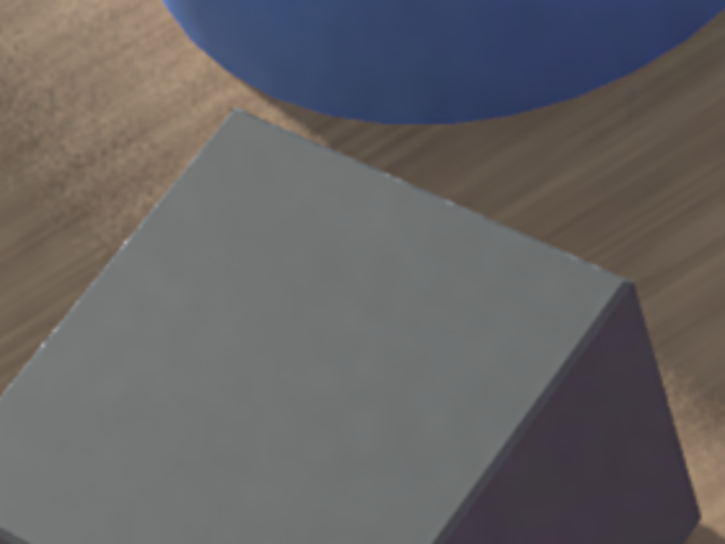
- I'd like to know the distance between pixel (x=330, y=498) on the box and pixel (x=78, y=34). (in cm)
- 14.3 centimetres.
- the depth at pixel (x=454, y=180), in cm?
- 44.4 centimetres.
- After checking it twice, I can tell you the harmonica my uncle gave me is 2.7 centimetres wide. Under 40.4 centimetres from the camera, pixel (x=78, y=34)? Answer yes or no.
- No.
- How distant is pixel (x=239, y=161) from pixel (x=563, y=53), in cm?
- 7.2 centimetres.
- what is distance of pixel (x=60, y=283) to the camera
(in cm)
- 45 centimetres.
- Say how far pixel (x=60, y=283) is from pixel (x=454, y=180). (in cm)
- 5.7 centimetres.
